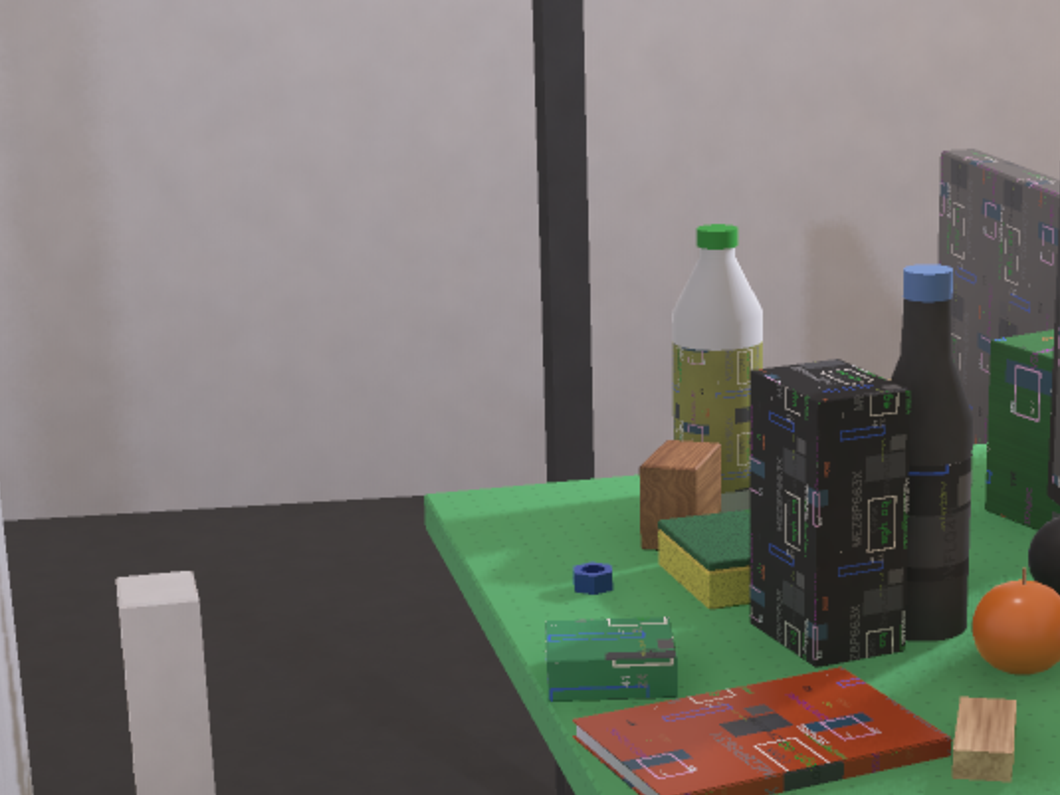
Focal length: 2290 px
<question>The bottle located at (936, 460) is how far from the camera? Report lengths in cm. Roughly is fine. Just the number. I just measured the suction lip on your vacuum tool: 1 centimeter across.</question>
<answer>140</answer>
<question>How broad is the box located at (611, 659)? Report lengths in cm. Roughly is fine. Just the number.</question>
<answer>8</answer>
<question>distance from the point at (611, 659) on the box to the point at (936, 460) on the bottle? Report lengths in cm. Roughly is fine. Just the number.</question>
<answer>24</answer>
